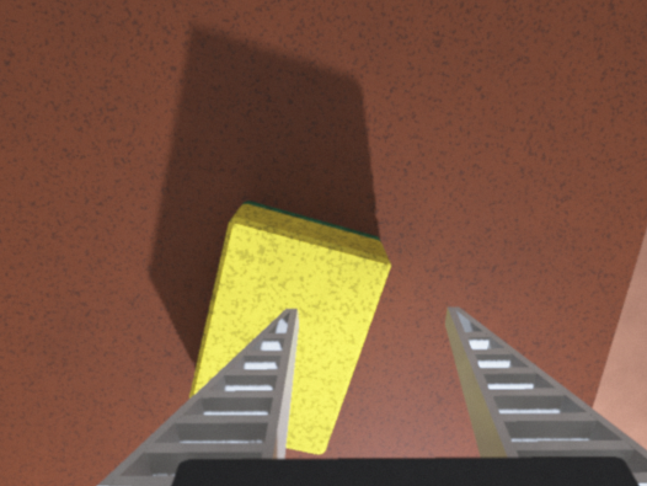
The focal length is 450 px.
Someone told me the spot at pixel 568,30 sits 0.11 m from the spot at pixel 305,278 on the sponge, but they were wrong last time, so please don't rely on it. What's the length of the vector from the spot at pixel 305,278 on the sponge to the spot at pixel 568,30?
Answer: A string stretched from the spot at pixel 305,278 on the sponge to the spot at pixel 568,30 would measure 0.15 m.
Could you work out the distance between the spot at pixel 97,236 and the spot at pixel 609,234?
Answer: A string stretched from the spot at pixel 97,236 to the spot at pixel 609,234 would measure 0.24 m.
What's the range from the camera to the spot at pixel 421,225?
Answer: The depth of the spot at pixel 421,225 is 0.21 m.
